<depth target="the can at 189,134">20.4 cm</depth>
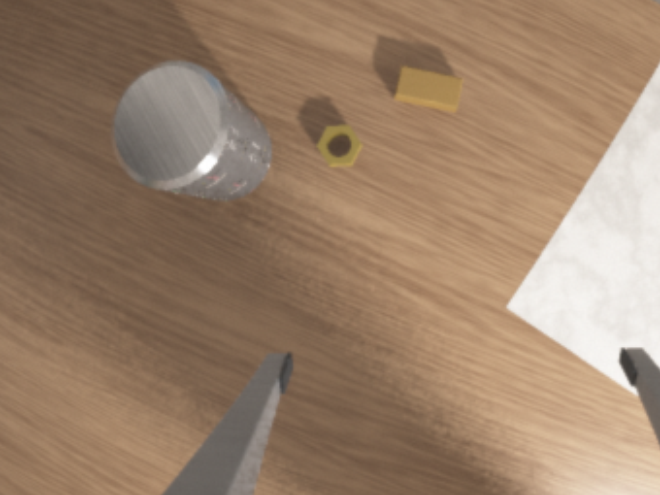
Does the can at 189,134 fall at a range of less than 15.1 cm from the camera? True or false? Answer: false
